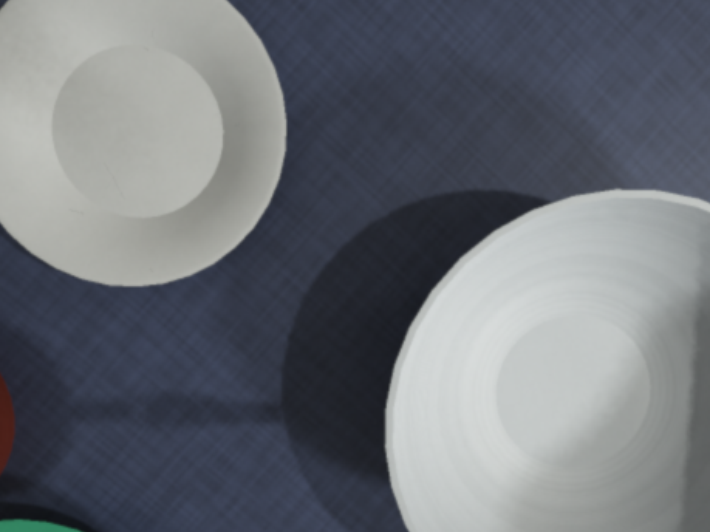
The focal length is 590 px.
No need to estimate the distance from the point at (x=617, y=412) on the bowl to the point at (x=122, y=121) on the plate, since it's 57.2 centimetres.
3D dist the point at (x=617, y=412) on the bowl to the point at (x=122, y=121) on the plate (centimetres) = 57.2
